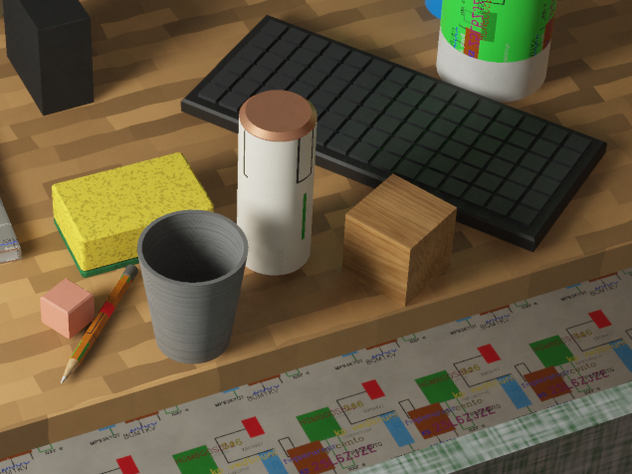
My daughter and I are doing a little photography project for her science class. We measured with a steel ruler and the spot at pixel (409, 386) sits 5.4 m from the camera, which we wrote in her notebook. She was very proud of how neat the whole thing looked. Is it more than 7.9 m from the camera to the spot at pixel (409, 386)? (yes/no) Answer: no
